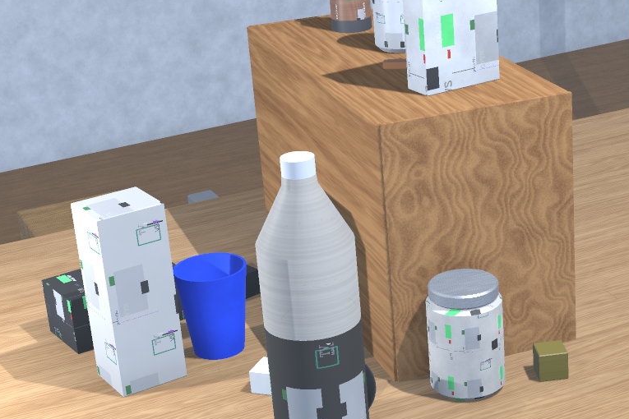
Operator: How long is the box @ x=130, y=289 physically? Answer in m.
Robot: 0.21 m
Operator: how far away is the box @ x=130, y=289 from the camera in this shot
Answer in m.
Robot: 1.46 m
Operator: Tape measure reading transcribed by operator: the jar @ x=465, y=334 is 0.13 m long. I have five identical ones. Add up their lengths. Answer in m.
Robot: 0.65 m
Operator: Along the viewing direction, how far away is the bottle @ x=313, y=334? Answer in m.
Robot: 1.2 m
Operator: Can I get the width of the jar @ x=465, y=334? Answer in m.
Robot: 0.07 m
